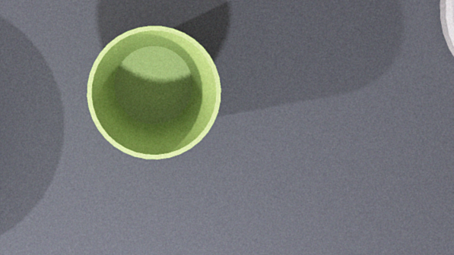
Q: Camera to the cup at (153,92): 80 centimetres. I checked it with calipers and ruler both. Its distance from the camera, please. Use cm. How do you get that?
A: Distance from the camera = 80.0 cm (from the question)
There's nothing to calculate: the depth is 80.0 cm.
